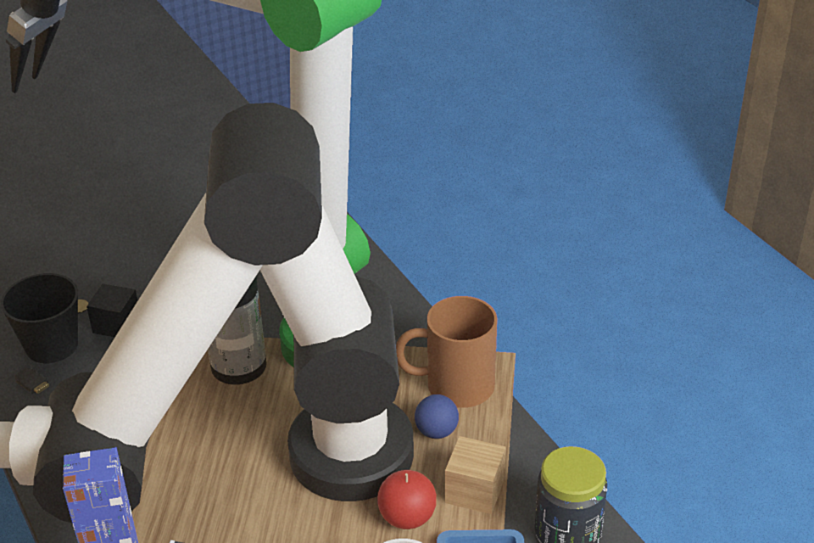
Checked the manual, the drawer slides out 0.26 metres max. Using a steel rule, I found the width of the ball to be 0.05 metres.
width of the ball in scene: 0.05 metres
